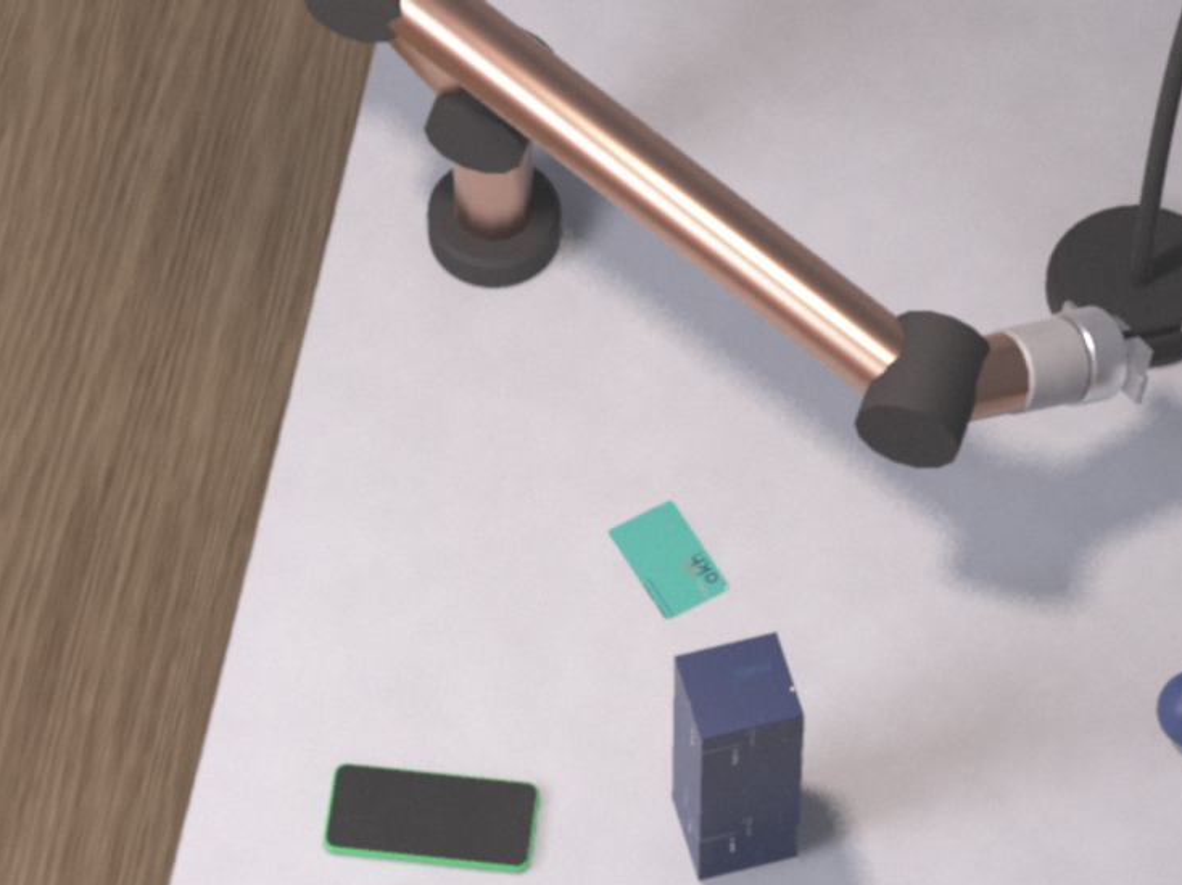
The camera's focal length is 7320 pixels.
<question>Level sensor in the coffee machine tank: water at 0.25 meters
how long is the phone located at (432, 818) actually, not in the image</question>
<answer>about 0.15 meters</answer>
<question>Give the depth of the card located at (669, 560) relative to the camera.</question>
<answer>about 5.25 meters</answer>
